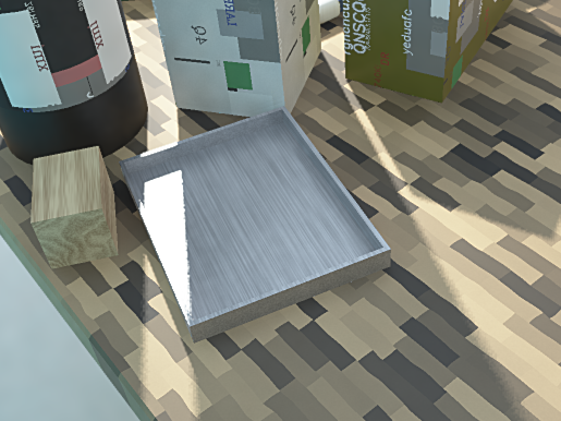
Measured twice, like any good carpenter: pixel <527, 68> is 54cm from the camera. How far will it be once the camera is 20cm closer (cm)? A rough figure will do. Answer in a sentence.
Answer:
That comes to 34cm.
